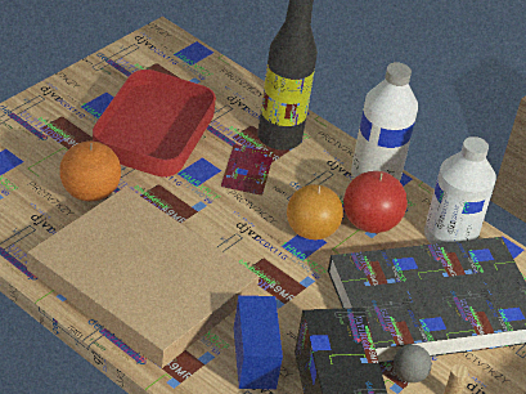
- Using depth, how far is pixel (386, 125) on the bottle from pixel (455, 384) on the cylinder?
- Approximately 0.36 meters.
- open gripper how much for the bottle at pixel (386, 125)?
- Roughly 0.06 meters.
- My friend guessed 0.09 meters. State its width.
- Looks like 0.06 meters.
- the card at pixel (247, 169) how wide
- Somewhere near 0.05 meters.
